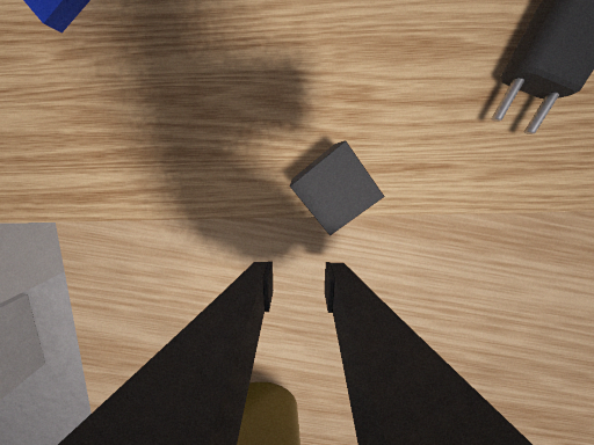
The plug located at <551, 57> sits 3.5 in from the camera.
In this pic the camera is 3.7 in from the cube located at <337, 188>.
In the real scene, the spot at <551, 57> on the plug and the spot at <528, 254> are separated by 4.4 in, point to point.
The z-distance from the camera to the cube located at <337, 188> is 3.7 in.
